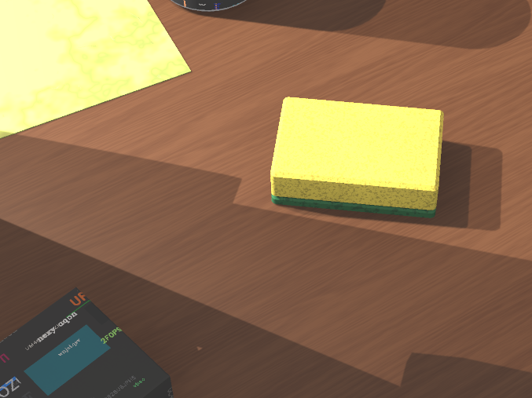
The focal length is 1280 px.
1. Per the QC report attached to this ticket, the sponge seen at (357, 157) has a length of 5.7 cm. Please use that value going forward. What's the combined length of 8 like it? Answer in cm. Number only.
45.6
